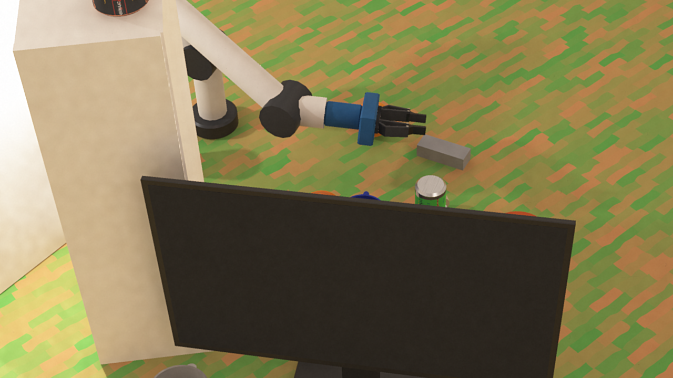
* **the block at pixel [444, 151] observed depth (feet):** 7.3
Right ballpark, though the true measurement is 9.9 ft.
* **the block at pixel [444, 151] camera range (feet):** 9.9
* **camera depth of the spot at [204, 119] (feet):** 10.3
